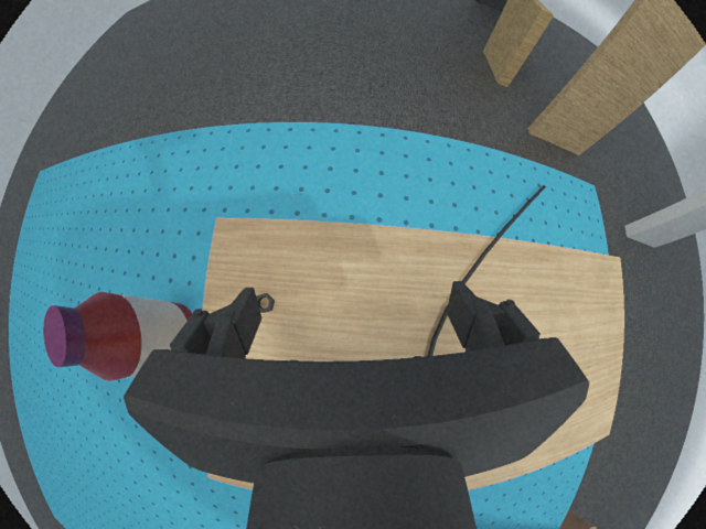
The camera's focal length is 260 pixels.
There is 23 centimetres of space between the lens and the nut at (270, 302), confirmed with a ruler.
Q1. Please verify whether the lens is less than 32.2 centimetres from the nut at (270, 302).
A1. yes

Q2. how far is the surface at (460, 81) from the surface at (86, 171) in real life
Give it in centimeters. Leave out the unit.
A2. 212.9

